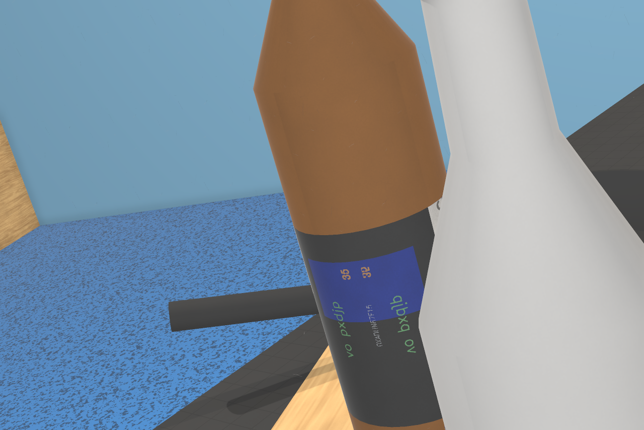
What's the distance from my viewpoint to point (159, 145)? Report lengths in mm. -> 3710 mm
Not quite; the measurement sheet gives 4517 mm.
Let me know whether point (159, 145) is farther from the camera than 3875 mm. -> yes
